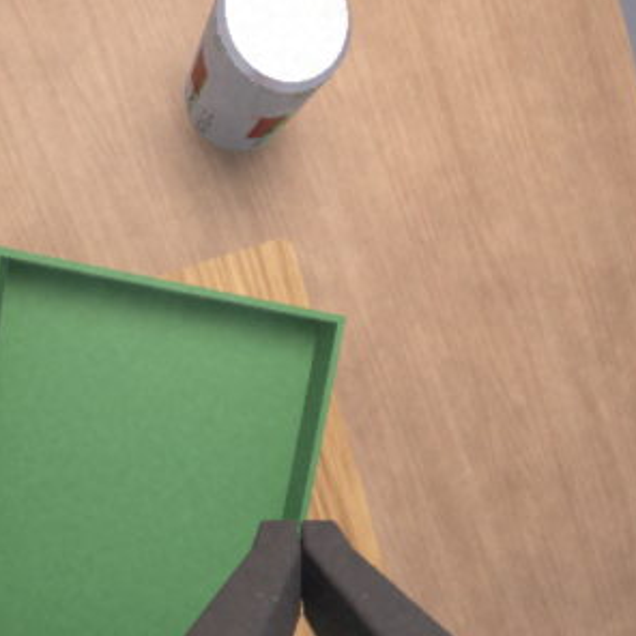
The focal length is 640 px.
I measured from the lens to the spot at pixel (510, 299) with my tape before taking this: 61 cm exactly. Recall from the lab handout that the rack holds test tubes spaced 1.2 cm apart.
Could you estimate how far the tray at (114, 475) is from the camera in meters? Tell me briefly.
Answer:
Depth: 0.49 m.
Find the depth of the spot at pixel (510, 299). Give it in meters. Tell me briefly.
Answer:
The camera is 0.61 m from the spot at pixel (510, 299).
